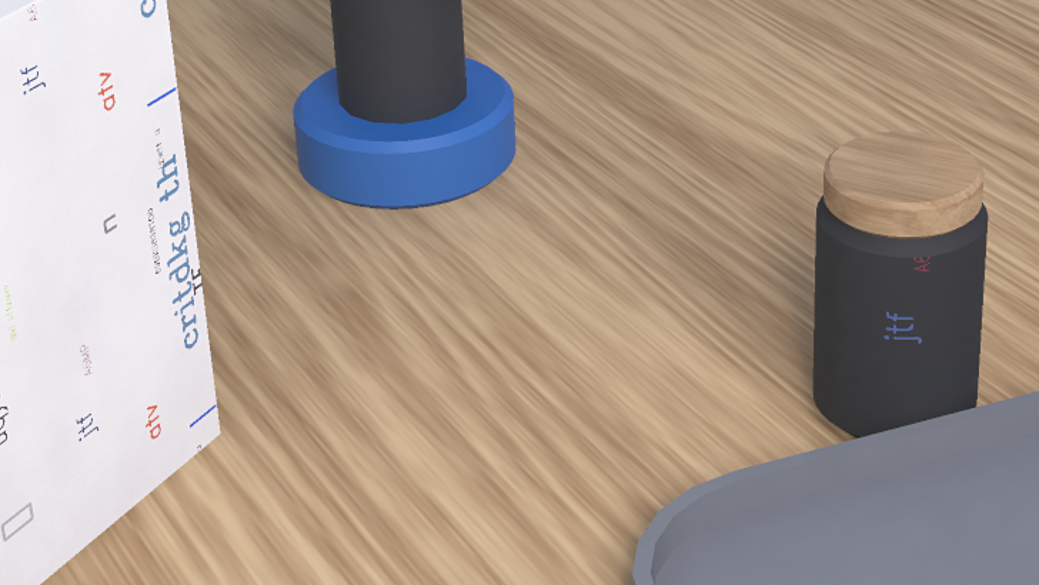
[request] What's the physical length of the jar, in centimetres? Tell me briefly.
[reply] Estimated 11cm.
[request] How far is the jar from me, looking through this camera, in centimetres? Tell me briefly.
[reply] 74.6cm, roughly.
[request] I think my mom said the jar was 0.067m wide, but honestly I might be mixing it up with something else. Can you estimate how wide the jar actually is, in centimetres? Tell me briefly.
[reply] Somewhere near 6.2cm.
